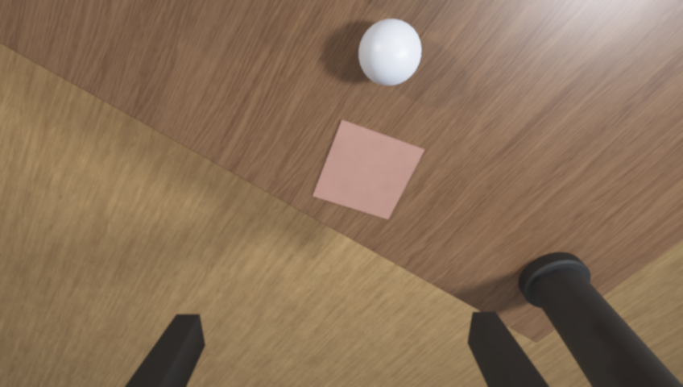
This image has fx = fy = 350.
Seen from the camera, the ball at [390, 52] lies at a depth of 29.6 centimetres.
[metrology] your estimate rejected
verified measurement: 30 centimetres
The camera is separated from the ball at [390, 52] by 30 centimetres.
